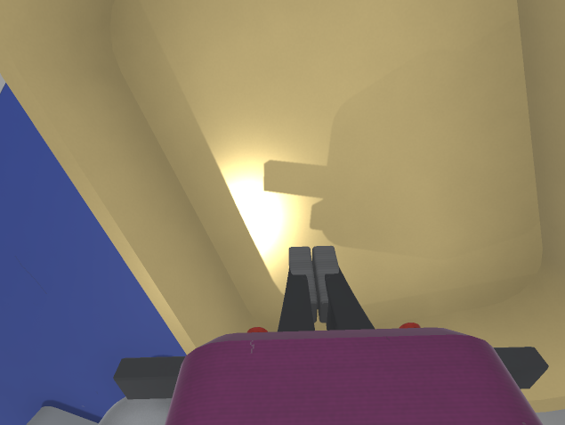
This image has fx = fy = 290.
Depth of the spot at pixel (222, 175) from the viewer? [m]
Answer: 0.129
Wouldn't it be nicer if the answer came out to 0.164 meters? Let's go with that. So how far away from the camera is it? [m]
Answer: 0.129
